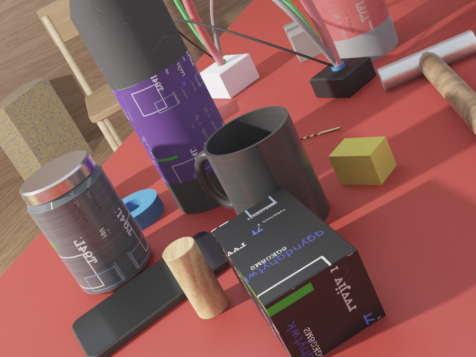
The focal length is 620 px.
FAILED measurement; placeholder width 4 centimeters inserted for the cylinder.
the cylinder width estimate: 2.7 centimeters
